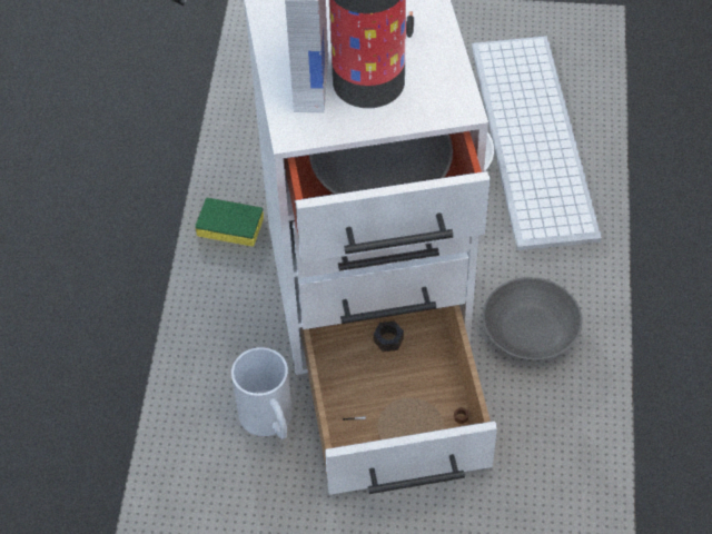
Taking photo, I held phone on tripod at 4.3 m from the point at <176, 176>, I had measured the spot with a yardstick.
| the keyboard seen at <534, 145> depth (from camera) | 3 m |
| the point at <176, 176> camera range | 4.3 m |
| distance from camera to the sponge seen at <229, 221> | 2.8 m |
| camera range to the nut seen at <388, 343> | 2.7 m |
